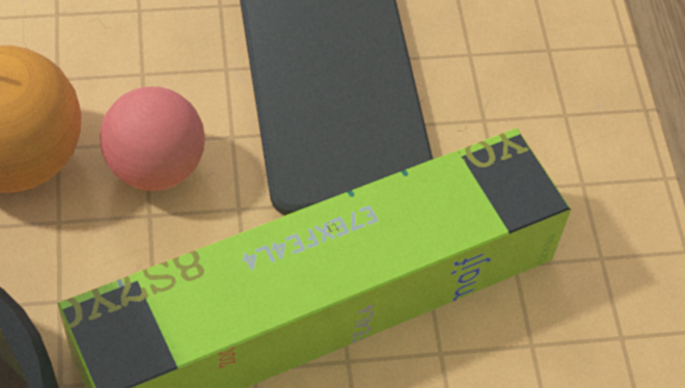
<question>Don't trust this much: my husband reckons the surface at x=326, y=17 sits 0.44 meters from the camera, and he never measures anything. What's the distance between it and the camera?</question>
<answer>Approximately 0.609 meters</answer>
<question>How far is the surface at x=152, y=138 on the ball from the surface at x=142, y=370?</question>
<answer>Approximately 0.102 meters</answer>
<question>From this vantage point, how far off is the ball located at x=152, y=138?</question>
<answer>Approximately 0.531 meters</answer>
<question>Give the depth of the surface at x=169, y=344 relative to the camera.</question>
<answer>Approximately 0.48 meters</answer>
